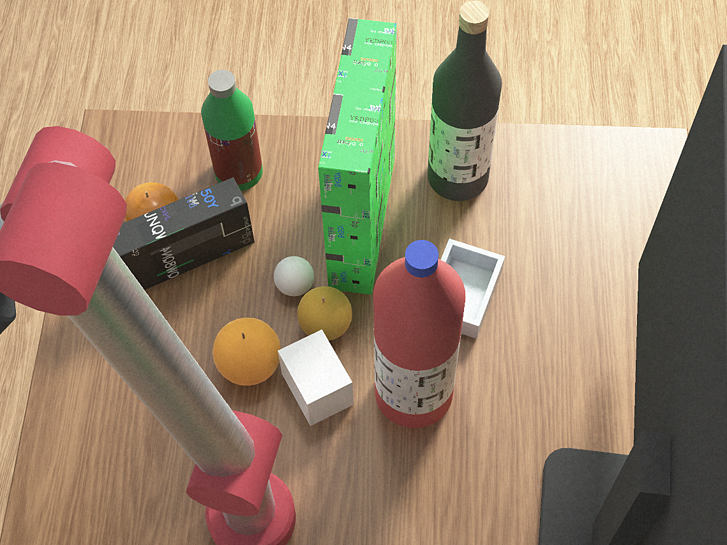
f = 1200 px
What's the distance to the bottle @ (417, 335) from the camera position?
1.119 m

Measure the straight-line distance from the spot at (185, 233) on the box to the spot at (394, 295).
0.342 m

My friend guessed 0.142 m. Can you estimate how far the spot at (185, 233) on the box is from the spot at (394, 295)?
0.342 m

